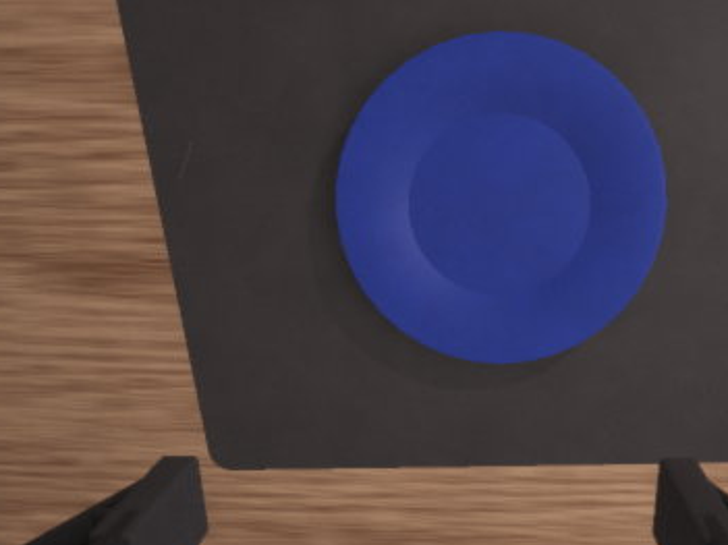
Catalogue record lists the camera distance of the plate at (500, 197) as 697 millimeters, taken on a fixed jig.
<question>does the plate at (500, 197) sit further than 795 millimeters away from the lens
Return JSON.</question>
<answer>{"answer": false}</answer>
